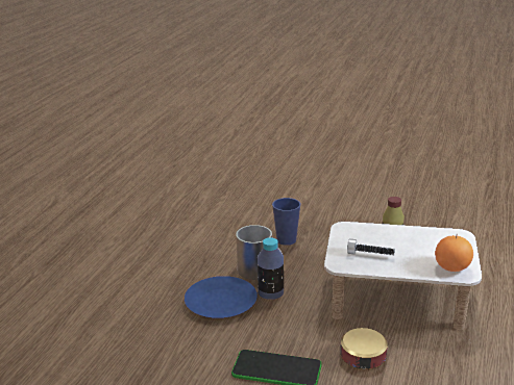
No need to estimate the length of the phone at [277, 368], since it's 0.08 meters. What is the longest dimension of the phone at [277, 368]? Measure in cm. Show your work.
Actual span ≈ 8.0 cm (from the question)
No estimate is needed, so the answer is 8.0 cm.
